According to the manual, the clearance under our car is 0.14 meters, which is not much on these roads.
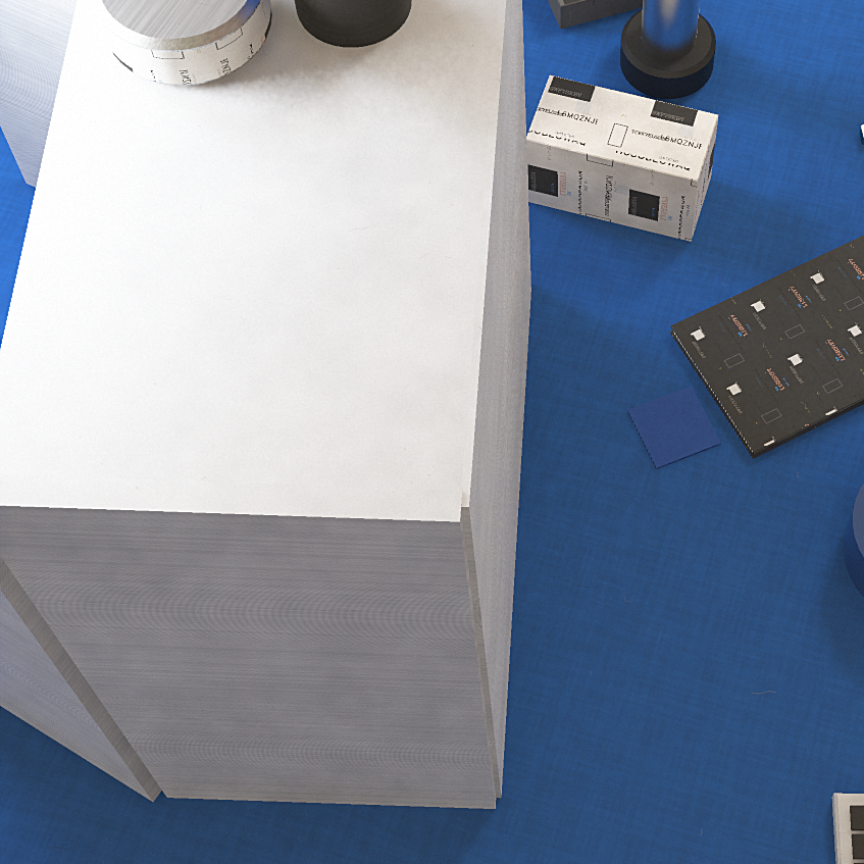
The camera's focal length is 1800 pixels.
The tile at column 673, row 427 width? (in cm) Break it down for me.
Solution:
Distance ≈ 133.4 cm
Endpoints: (641, 439), (706, 414)
Size in pixels = √((706 − 641)² + (439 − 414)²) = 70 px
True size = distance × size in pixels / focal length = 133.4 × 70 / 1800 = 5.2 cm
